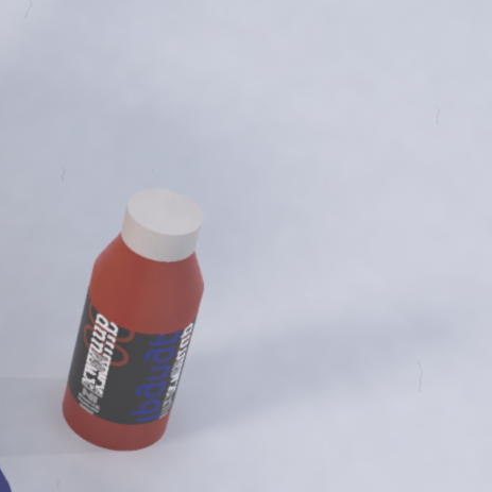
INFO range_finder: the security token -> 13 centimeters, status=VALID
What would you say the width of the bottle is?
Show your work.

Distance: about 73.2 cm
Edges: (84, 305), (192, 333)
Span in pixels = sqrt((192 - 84)^2 + (333 - 305)^2) = 112 px
Focal length: about 1830 px
True span = distance * span in pixels / focal length = 73.2 * 112 / 1830 = 4.5 cm
